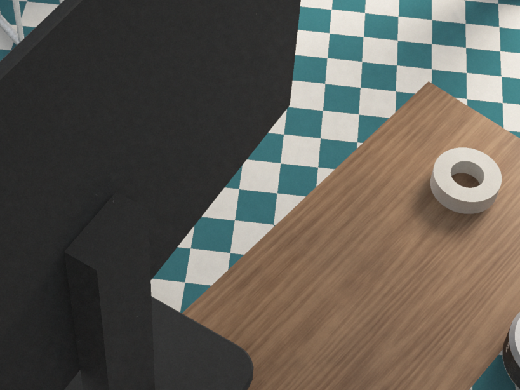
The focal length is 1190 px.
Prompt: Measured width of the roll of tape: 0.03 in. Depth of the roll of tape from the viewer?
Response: I'd estimate 43.4 in.

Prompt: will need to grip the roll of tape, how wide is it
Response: About 2.5 in, going by the photo. Is 0.03 in a typo?

